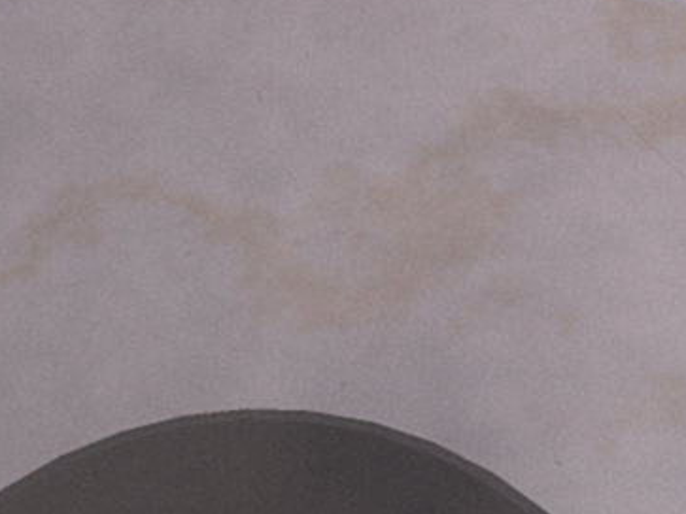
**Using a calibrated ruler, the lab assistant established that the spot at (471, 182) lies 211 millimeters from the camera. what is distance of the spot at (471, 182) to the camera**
211 millimeters

